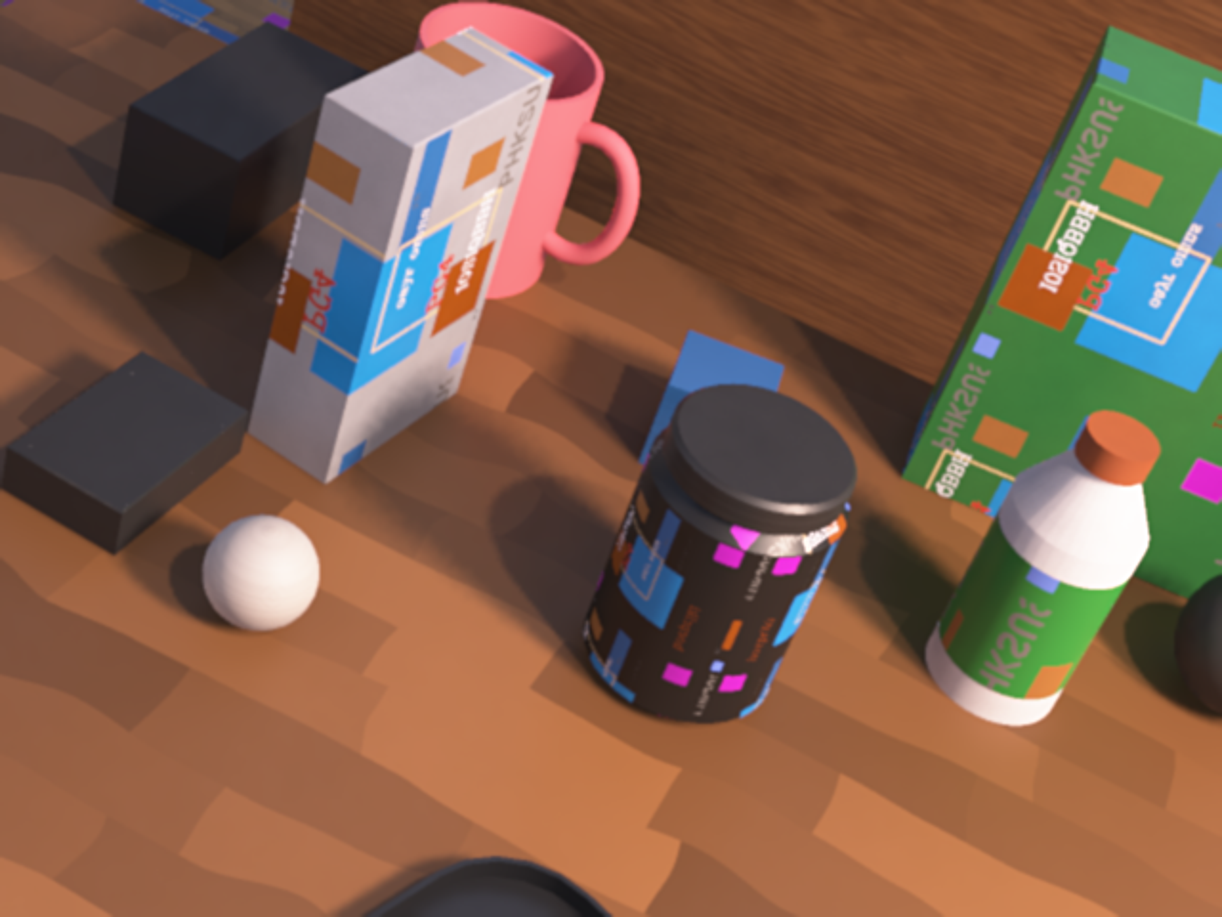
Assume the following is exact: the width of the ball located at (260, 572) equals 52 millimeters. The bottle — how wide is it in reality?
The span of the bottle from edge to edge is 71 millimeters.
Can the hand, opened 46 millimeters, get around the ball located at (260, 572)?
No
